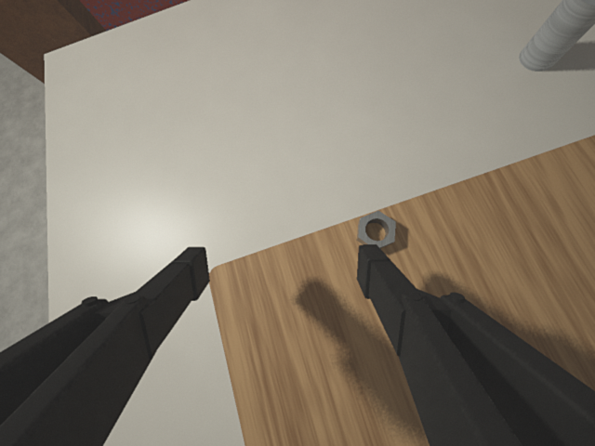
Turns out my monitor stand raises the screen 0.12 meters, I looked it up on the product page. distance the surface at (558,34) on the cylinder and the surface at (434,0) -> Approximately 0.113 meters.
